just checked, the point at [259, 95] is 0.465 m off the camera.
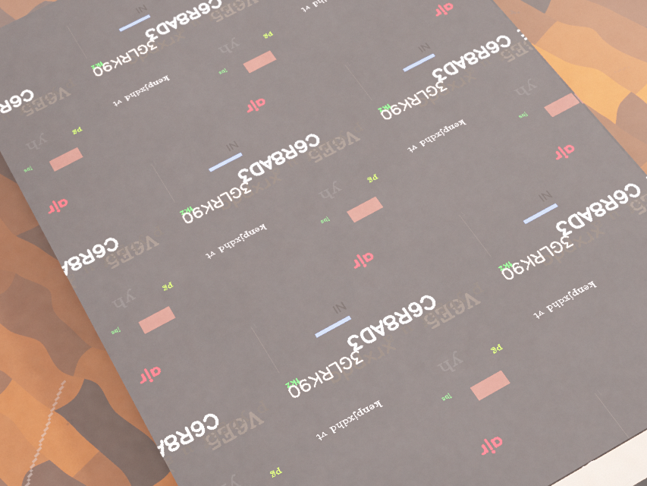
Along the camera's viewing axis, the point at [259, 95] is 0.465 m out.
